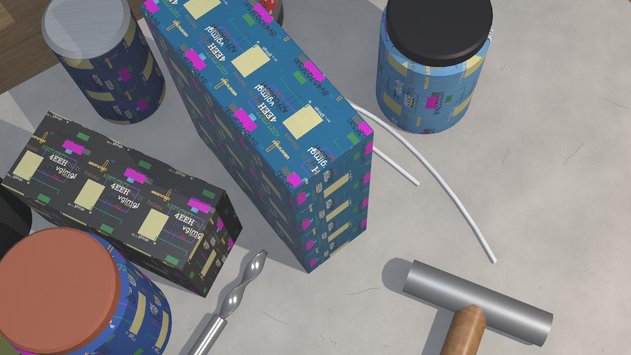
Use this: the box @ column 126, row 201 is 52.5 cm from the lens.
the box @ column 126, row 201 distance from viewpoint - 52.5 cm
